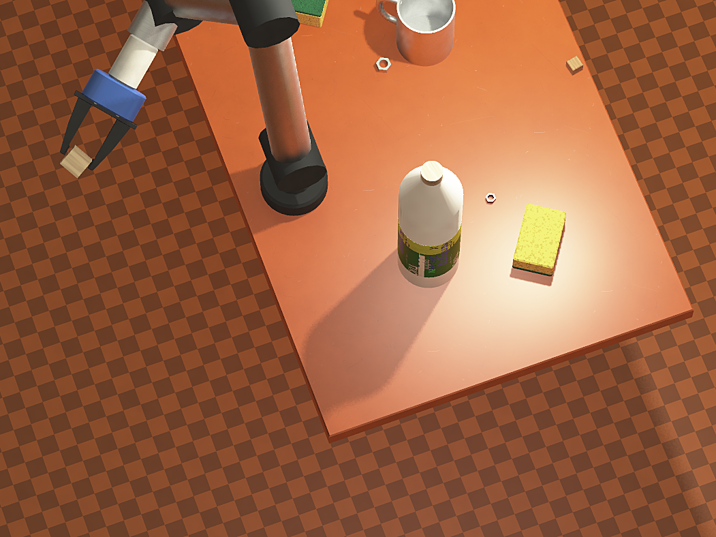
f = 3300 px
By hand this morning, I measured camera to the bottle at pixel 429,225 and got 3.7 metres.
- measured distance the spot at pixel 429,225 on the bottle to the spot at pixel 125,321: 1 metre.
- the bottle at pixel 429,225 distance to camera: 3.7 metres.
